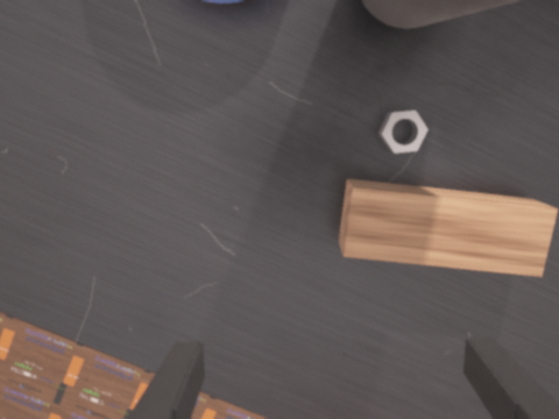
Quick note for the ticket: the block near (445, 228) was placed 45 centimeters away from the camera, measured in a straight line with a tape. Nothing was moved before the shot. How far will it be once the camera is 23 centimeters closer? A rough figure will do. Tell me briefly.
That would be 22 centimeters.
